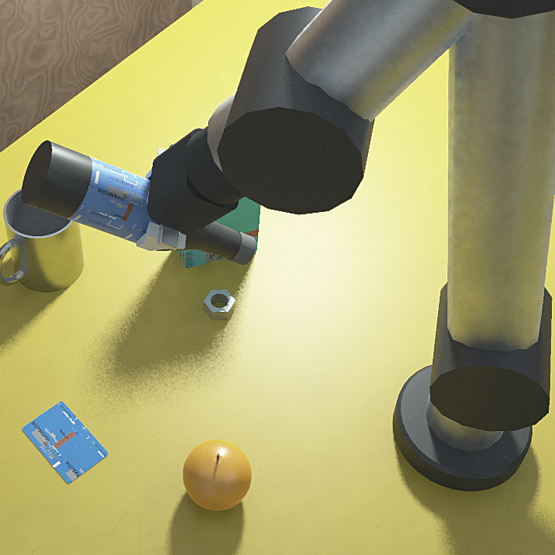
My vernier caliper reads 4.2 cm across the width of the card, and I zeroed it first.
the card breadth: 4.2 cm
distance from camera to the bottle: 72.8 cm
